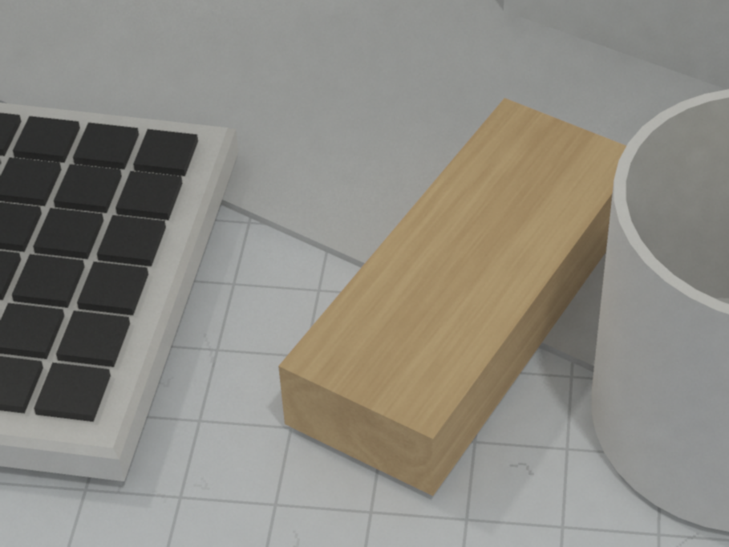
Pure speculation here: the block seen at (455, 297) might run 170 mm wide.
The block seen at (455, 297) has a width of 54 mm.
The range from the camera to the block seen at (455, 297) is 469 mm.
